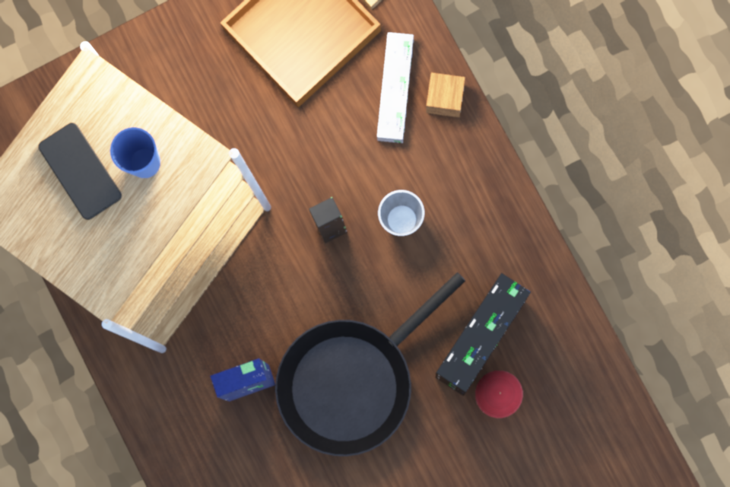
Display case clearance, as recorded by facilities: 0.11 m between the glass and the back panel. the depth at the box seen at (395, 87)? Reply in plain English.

2.98 m.

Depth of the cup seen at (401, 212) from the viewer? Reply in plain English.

2.98 m or so.

